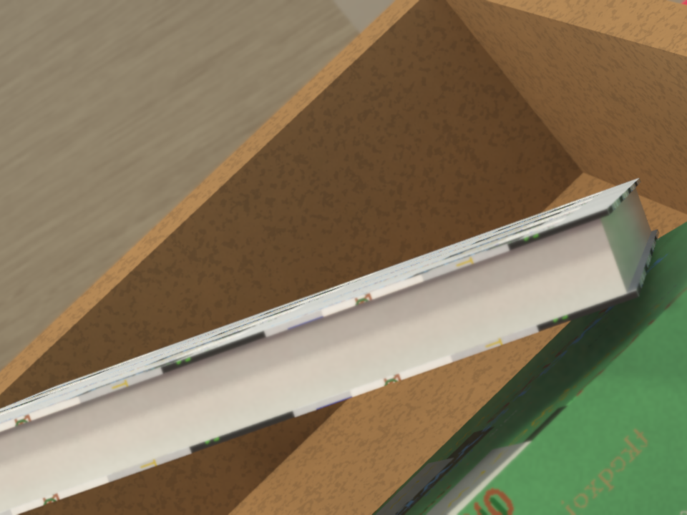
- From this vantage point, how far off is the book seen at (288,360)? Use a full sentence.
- Along the camera's viewing axis, the book seen at (288,360) is 36.3 cm out.
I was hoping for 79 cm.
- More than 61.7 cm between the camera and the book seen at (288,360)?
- No
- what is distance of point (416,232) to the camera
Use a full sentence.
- In camera coordinates, point (416,232) has a depth of 69.4 cm.
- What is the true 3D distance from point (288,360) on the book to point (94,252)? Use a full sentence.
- Measured point to point, point (288,360) on the book and point (94,252) are 319.1 cm apart.
